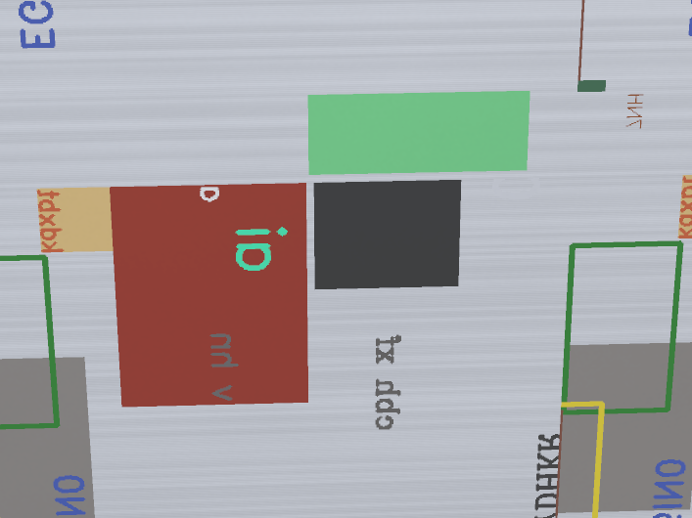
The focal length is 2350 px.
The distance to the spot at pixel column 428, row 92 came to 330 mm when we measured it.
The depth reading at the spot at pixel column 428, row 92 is 330 mm.
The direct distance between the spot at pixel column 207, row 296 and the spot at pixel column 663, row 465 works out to 76 mm.
